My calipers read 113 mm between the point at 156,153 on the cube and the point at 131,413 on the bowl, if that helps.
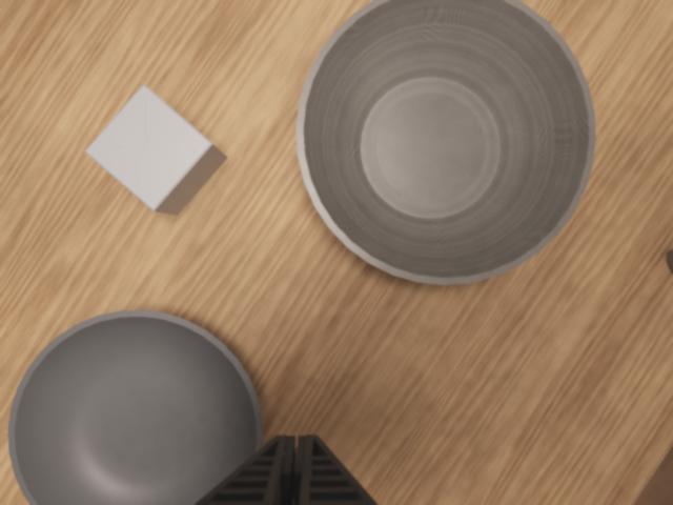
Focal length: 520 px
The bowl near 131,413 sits 222 mm from the camera.
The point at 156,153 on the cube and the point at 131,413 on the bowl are 113 mm apart.
